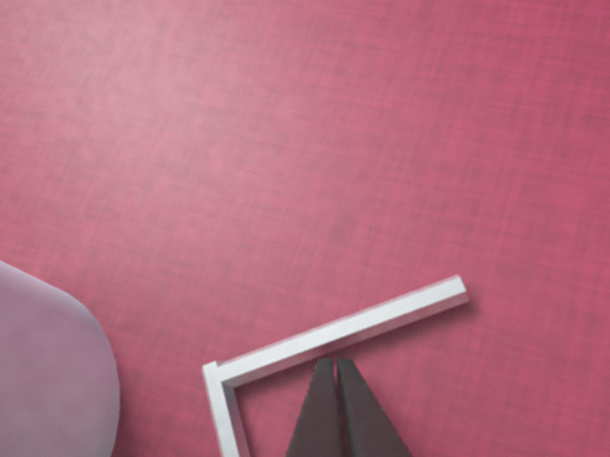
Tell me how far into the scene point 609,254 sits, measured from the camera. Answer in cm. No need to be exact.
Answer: 13 cm
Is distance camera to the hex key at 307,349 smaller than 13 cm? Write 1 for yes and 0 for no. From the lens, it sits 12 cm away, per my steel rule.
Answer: 1
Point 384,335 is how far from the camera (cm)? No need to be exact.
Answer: 12 cm
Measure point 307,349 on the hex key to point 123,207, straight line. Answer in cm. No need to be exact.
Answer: 6 cm
